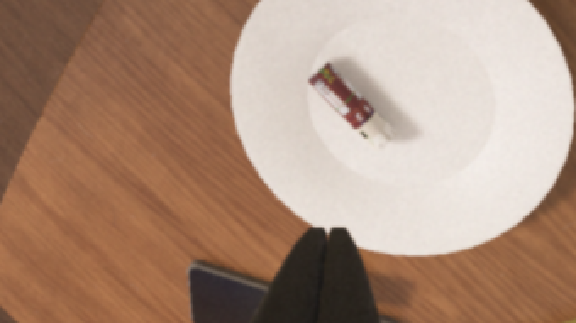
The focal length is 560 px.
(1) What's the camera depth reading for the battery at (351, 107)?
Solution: around 26.8 centimetres
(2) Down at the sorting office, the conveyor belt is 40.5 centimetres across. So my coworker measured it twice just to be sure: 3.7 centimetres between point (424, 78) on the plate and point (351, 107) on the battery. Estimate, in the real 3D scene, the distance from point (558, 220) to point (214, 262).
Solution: around 22.3 centimetres
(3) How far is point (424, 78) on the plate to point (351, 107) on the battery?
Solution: 3.7 centimetres
